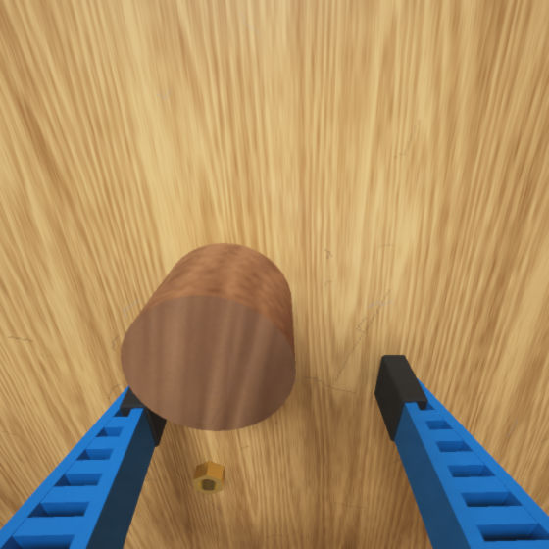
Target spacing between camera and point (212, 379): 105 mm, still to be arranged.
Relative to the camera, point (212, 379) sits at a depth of 82 mm.
